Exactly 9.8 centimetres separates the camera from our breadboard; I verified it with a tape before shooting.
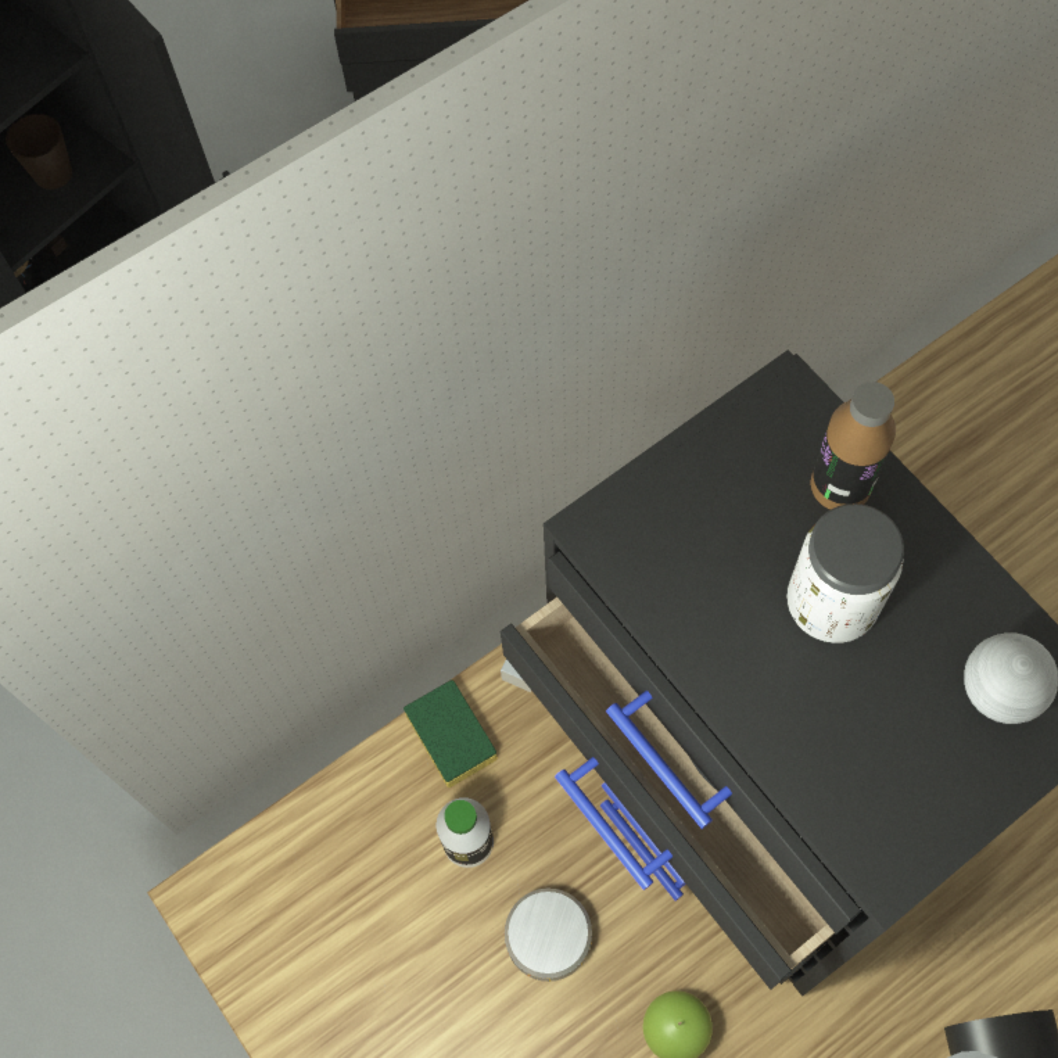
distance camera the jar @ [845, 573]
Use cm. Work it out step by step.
Real size ≈ 6.7 cm
Edge pixels: (802, 551), (887, 594)
Size in the image = √((887 − 802)² + (594 − 551)²) = 95 px
Focal length ≈ 1500 px
Distance = focal length × real size ÷ size in the image = 1500 × 6.7 ÷ 95 = 105.8 cm
